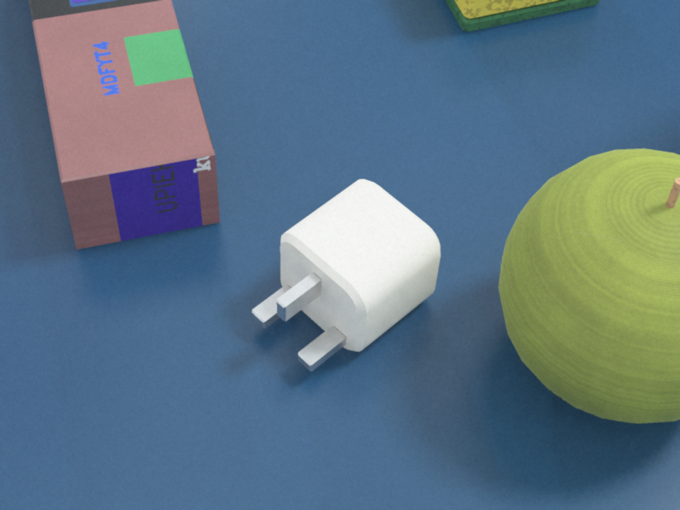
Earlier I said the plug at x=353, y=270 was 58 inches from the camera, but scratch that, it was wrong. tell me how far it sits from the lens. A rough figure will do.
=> 14 inches
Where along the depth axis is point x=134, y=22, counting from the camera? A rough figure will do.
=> 17 inches
